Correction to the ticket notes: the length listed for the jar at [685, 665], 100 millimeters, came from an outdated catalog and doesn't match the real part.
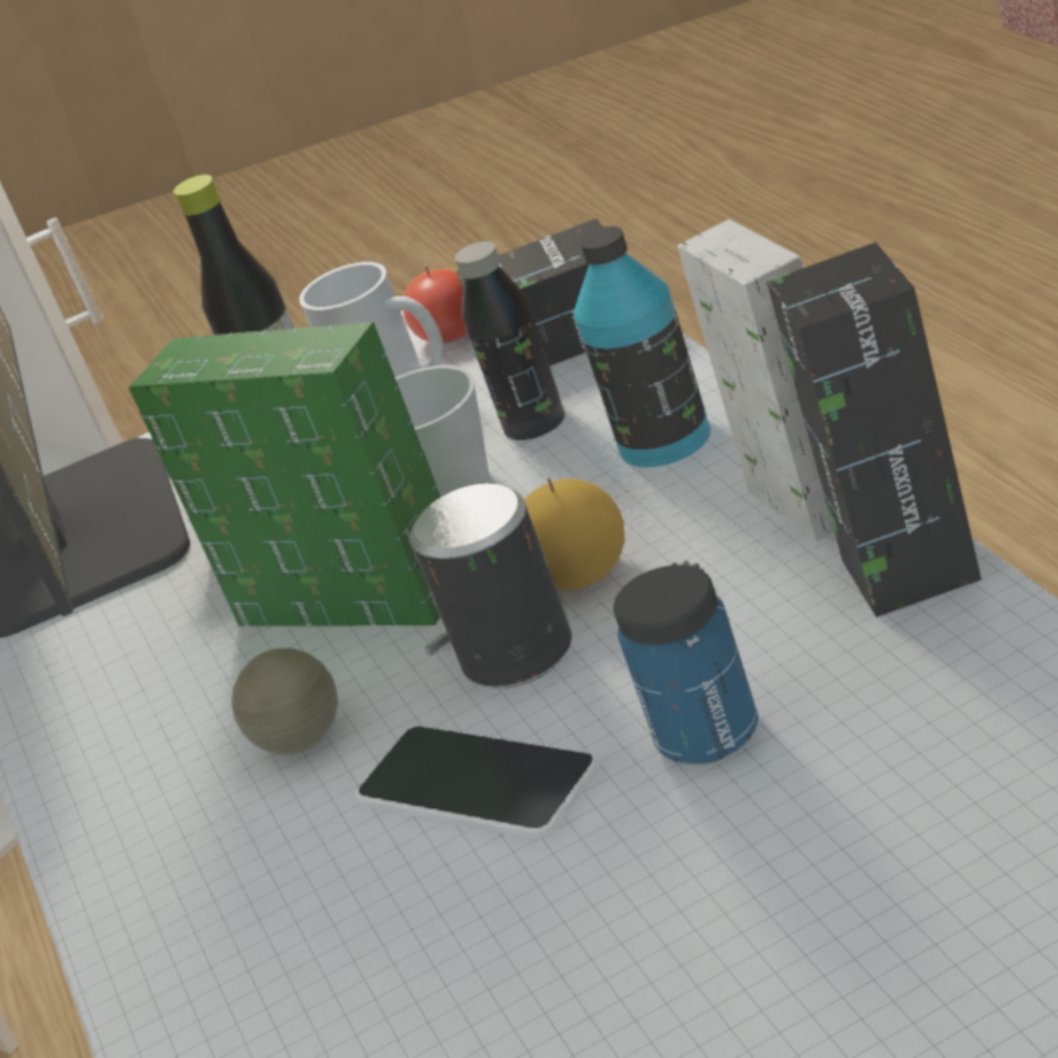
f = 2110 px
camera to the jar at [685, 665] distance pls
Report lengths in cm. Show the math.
Actual size ~ 11.3 cm
Opposite edges: (653, 570), (717, 760)
Size in pixels = sqrt((717 - 653)**2 + (760 - 570)**2) = 200 px
Depth = focal length * actual size / size in pixels = 2110 * 11.3 / 200 = 119.2 cm
